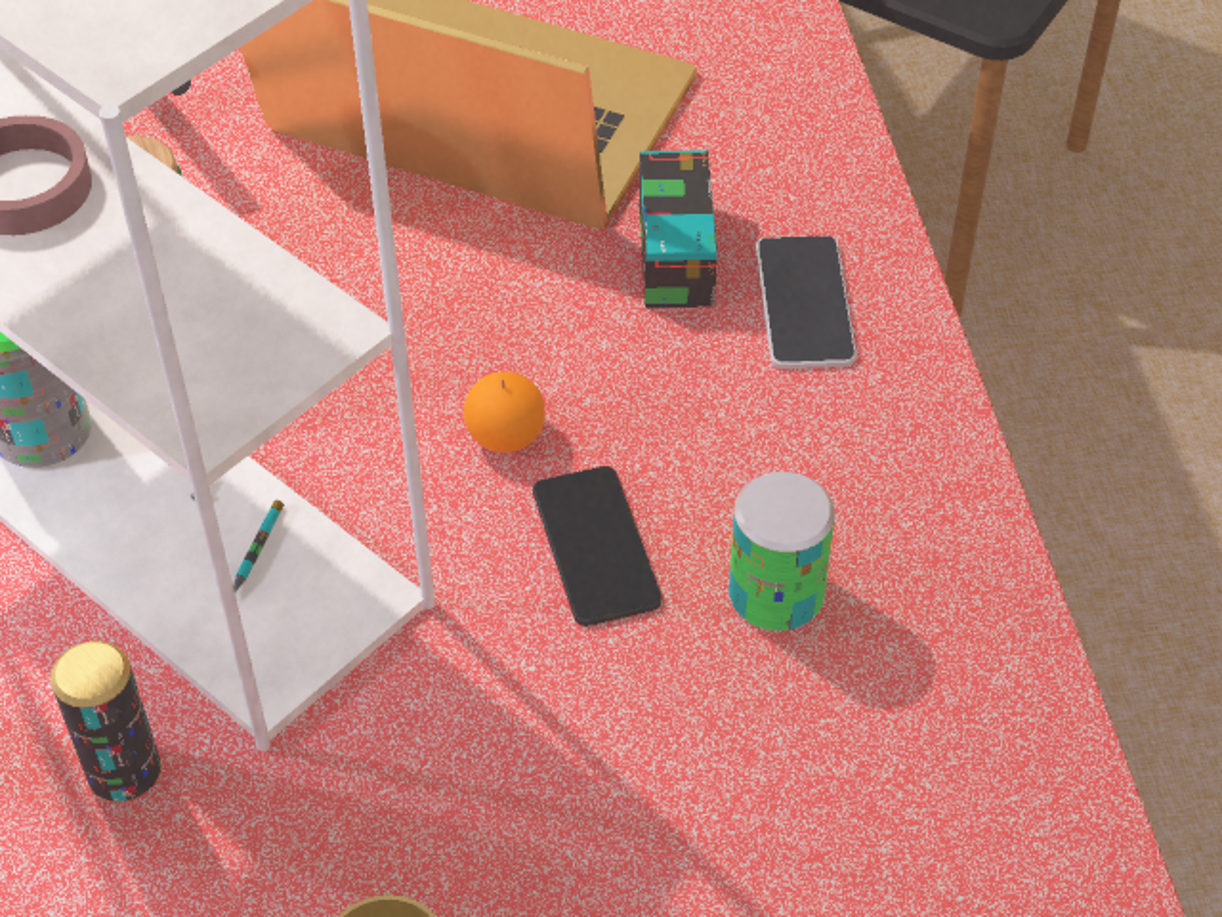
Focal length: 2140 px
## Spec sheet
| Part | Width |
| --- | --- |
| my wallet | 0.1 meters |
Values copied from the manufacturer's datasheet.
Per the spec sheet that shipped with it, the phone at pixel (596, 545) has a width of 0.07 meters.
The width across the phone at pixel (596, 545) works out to 0.07 meters.
